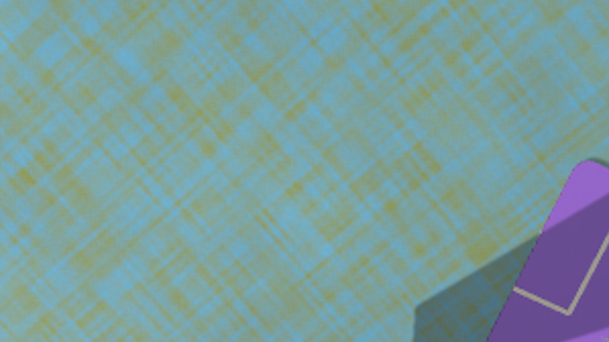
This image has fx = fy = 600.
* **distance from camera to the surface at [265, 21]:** 120 mm.
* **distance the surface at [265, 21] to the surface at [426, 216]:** 49 mm.
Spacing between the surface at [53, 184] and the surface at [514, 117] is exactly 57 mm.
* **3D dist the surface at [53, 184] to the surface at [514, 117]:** 57 mm.
